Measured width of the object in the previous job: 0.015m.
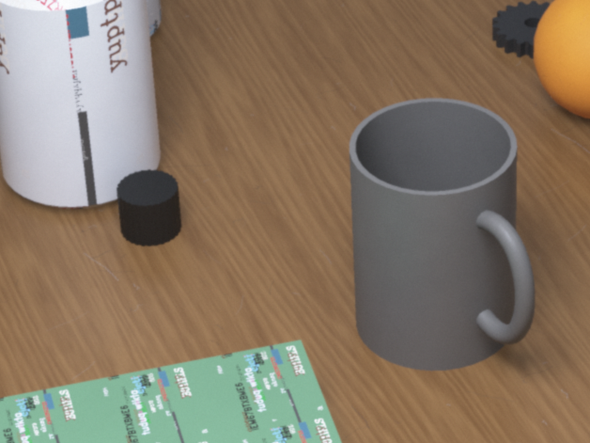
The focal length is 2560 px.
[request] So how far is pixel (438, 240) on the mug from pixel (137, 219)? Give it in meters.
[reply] 0.2m
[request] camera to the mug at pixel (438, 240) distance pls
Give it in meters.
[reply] 1.23m
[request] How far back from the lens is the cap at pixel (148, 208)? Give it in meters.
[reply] 1.36m
